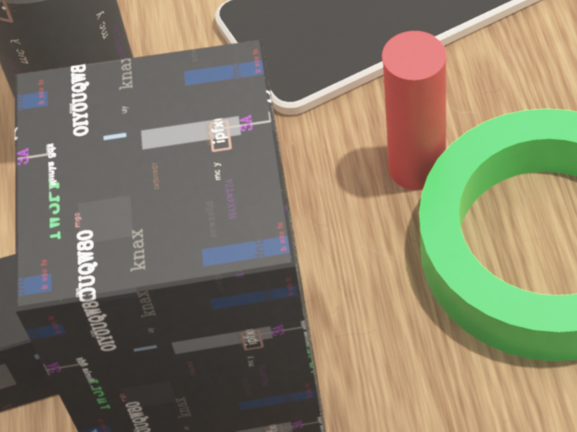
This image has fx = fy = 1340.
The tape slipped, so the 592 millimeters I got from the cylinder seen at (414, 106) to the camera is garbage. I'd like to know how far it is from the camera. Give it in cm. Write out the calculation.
Physical size ≈ 2.4 cm
Edges: (385, 110), (445, 110)
Size in the image = 445 − 385 = 60 px
Depth = focal length × physical size / size in the image = 1340 × 2.4 / 60 = 53.6 cm
